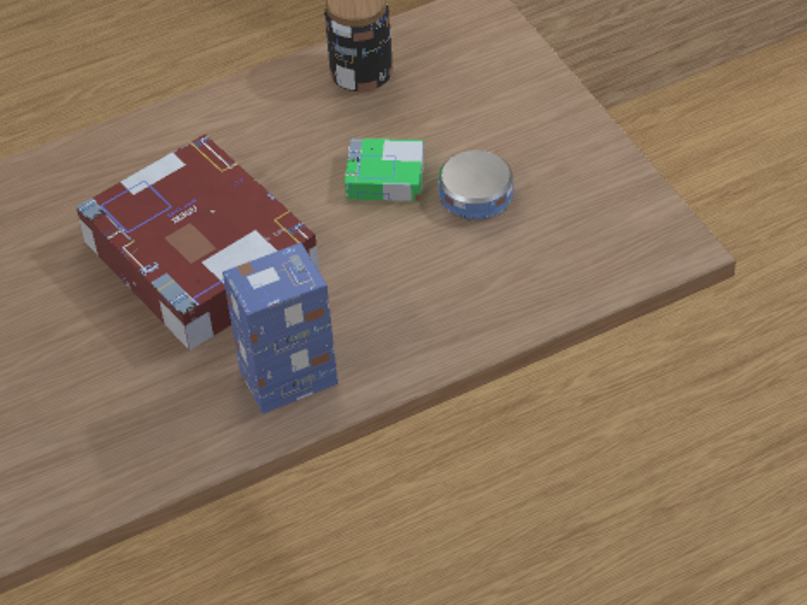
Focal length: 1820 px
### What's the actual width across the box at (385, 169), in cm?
9 centimetres

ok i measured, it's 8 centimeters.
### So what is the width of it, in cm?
8 centimetres

